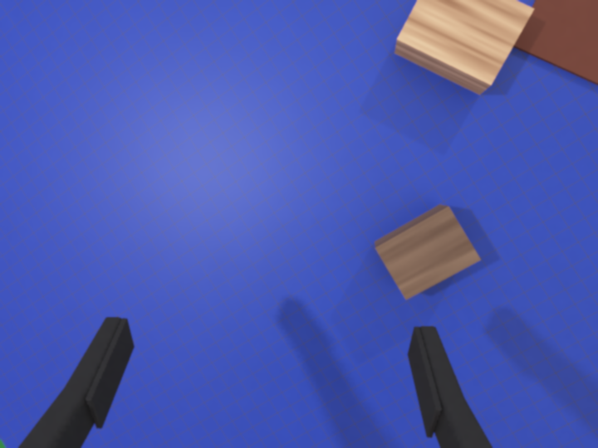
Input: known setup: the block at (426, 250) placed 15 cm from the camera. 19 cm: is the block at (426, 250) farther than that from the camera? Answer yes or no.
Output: No
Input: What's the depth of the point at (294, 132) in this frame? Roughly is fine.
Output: 17 cm
